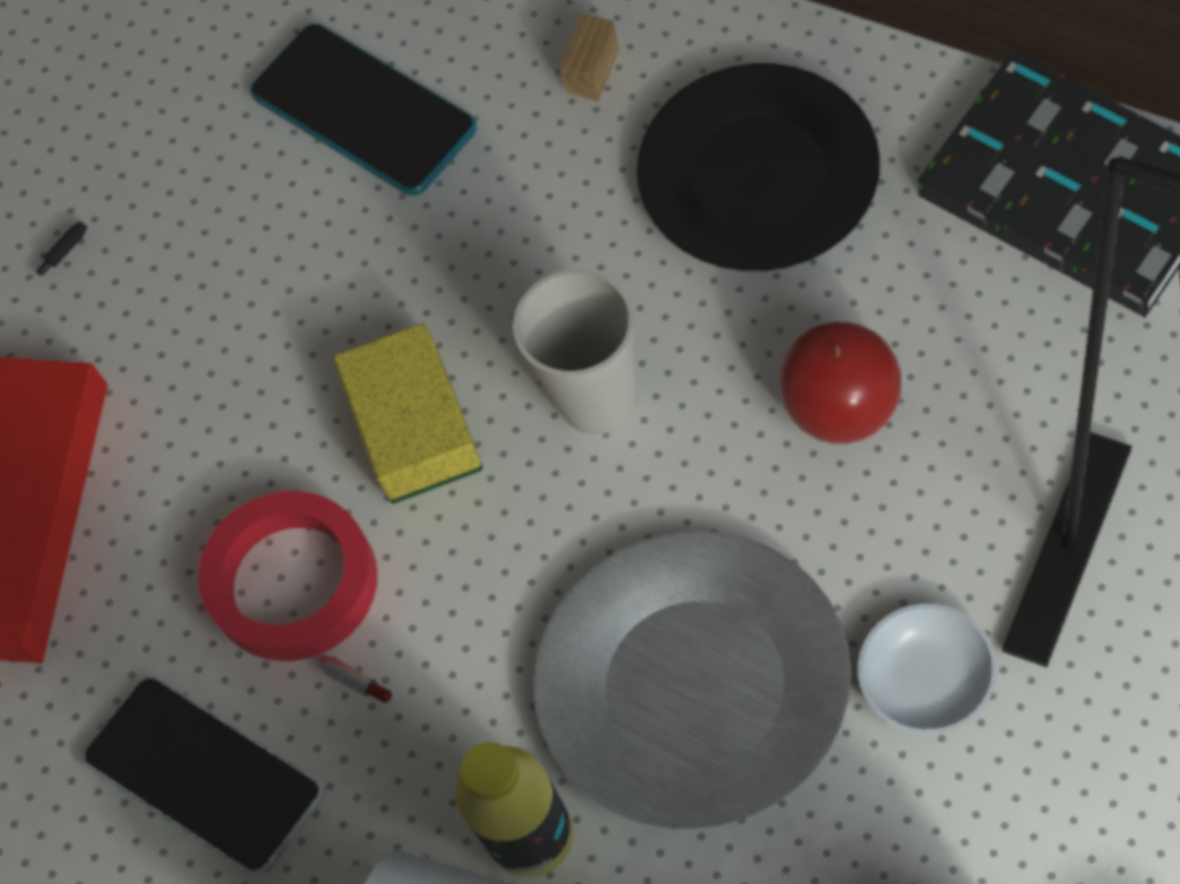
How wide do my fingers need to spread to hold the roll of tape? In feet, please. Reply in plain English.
Somewhere near 0.3 feet.

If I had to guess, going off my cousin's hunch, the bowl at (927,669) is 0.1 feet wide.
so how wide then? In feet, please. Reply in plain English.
That'd be about 0.3 feet.

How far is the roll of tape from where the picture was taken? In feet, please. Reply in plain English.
I'd estimate 4.6 feet.

